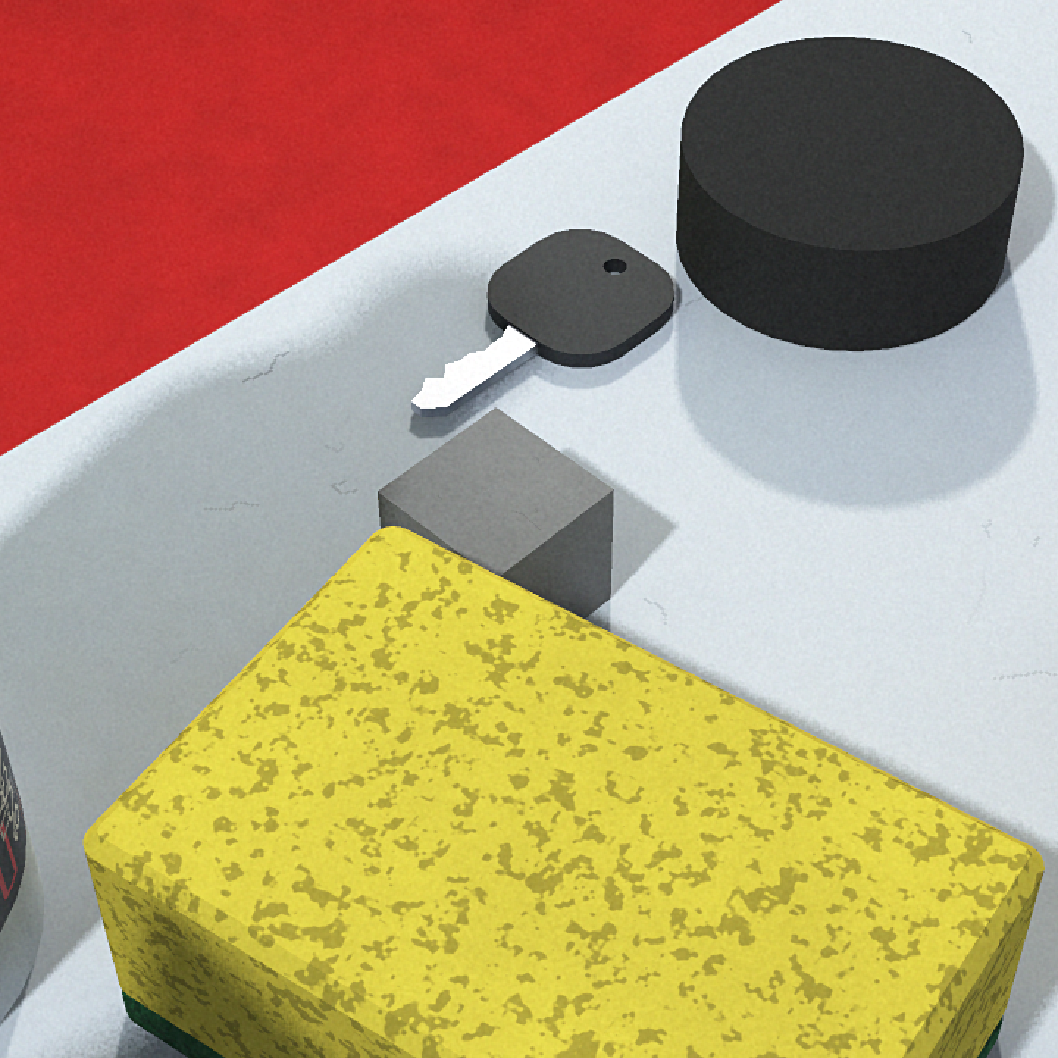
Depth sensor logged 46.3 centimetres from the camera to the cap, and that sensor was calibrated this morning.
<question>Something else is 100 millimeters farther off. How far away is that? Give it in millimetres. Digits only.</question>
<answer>563</answer>
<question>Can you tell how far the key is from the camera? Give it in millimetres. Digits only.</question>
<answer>474</answer>
